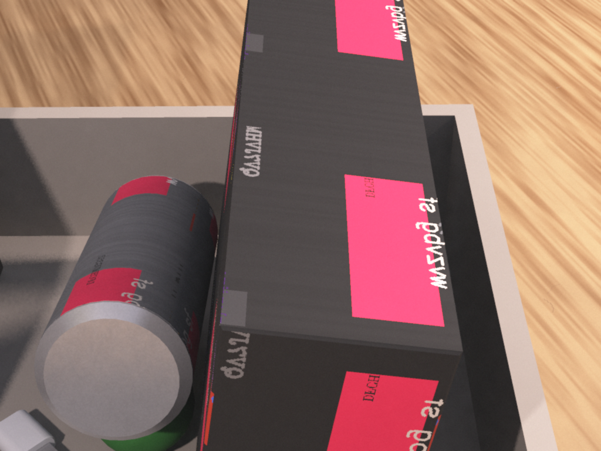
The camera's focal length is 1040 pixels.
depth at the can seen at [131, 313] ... 33.8 centimeters
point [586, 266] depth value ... 52.2 centimeters
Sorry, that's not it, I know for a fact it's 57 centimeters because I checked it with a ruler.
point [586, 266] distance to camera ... 57 centimeters
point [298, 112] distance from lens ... 35.6 centimeters
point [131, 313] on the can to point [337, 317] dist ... 11.5 centimeters
